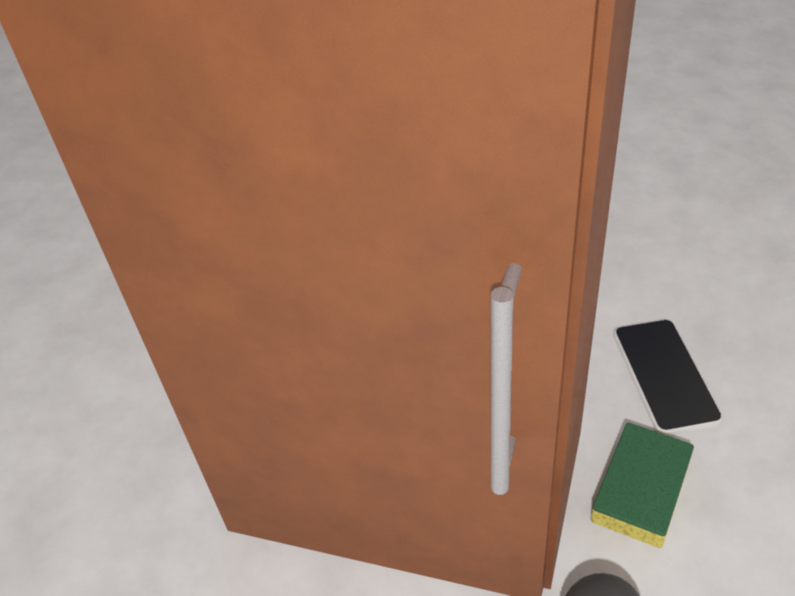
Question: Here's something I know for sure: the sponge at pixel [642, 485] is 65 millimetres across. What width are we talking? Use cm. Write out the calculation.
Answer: True size ≈ 6.5 cm (given)
No estimate is needed, so the answer is 6.5 cm.
